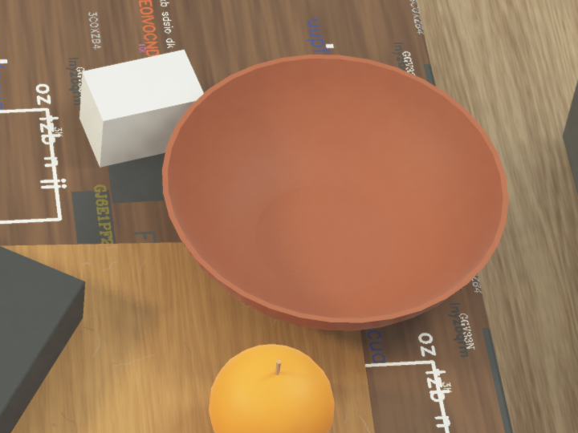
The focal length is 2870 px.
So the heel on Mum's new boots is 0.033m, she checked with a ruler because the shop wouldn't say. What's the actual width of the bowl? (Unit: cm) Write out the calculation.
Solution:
Distance ≈ 156.2 cm
Edge pixels: (163, 192), (507, 192)
Apparent span = 507 - 163 = 344 px
Real span = distance × apparent span / focal length = 156.2 × 344 / 2870 = 18.7 cm
